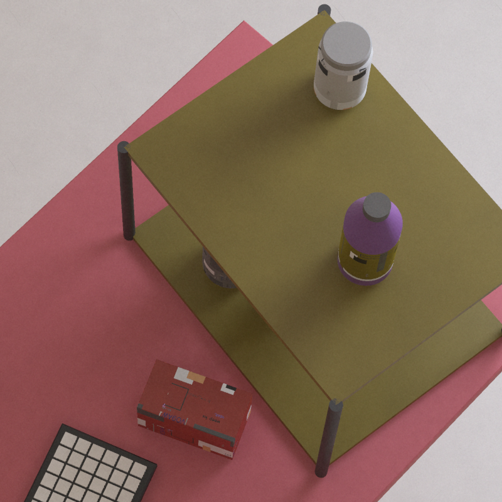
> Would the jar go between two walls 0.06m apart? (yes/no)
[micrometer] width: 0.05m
yes
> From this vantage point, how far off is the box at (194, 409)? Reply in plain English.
The z-distance from the camera to the box at (194, 409) is 2.06m.
